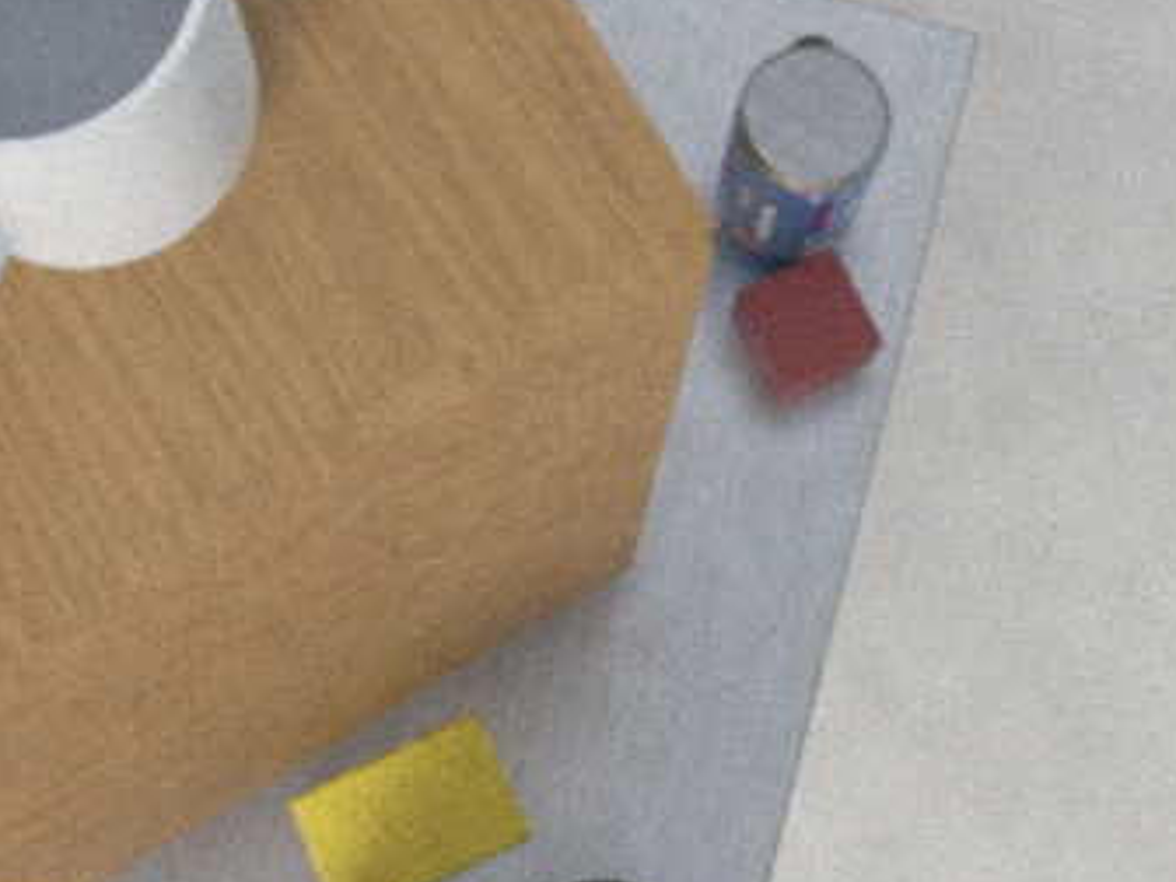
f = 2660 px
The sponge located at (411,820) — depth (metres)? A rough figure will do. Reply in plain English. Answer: The camera is separated from the sponge located at (411,820) by 1.12 meters.
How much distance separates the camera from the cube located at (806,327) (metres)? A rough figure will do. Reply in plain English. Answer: Measured from the camera, the cube located at (806,327) is 1.17 meters away.
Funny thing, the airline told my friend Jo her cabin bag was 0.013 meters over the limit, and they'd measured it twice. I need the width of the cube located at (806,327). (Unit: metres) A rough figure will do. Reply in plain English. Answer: Measured across, the cube located at (806,327) comes to 0.05 meters.
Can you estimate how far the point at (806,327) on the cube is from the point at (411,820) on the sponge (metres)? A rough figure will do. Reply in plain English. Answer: The direct distance between the point at (411,820) on the sponge and the point at (806,327) on the cube works out to 0.27 meters.
